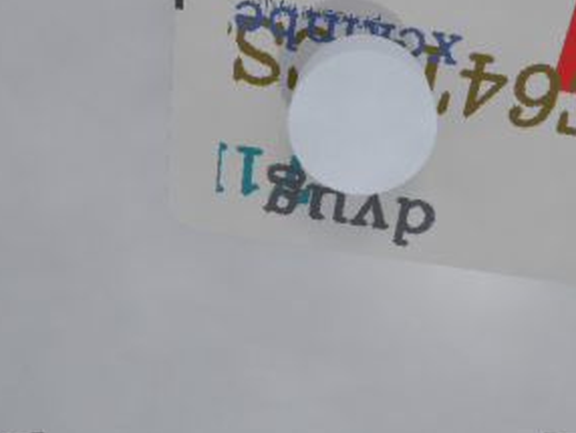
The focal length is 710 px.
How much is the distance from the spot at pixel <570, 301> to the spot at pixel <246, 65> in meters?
The distance from the spot at pixel <570, 301> to the spot at pixel <246, 65> is 0.187 meters.
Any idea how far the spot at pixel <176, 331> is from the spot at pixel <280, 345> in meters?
The straight-line distance between the spot at pixel <176, 331> and the spot at pixel <280, 345> is 0.053 meters.
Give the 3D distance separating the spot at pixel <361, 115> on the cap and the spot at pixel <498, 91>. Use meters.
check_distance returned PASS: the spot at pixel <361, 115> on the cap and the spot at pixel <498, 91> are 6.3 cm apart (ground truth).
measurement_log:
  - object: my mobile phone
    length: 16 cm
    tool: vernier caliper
The vector from the spot at pixel <361, 115> on the cap to the spot at pixel <498, 91> has a length of 0.063 meters.
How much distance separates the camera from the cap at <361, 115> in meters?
The depth of the cap at <361, 115> is 0.273 meters.
